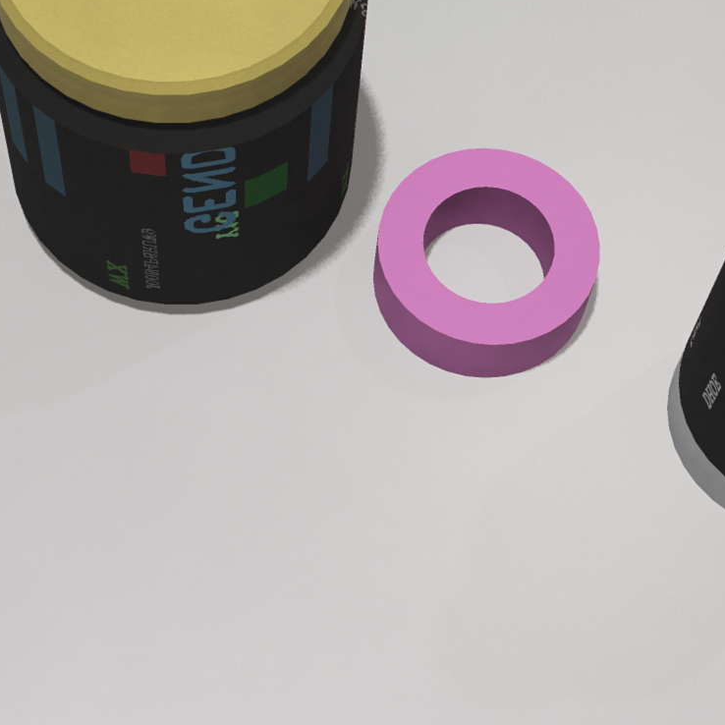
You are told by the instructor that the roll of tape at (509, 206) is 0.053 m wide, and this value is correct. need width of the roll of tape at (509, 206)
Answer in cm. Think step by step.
Actual size ≈ 5.3 cm (your figure)
Answer: 5.3 cm
